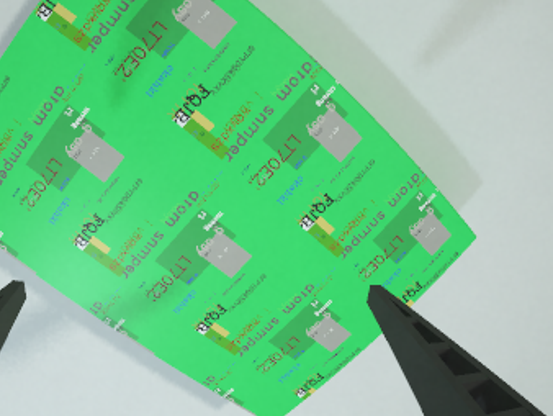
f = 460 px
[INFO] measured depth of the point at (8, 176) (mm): 175
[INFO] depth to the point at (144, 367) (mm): 259
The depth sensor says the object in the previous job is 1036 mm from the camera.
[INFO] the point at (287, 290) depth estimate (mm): 218
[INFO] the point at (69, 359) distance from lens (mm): 249
